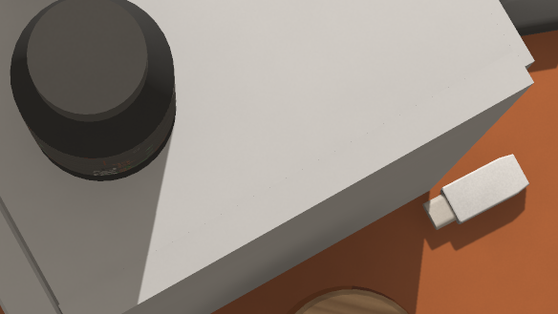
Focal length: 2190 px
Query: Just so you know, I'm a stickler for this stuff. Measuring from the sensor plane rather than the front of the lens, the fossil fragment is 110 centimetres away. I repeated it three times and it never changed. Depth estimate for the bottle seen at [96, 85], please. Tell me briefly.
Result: Roughly 54.3 centimetres.
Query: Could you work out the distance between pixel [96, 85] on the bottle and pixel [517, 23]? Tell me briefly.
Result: About 40.2 centimetres, straight-line.
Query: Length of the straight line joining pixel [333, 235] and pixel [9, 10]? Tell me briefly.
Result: It comes to 24.6 centimetres.
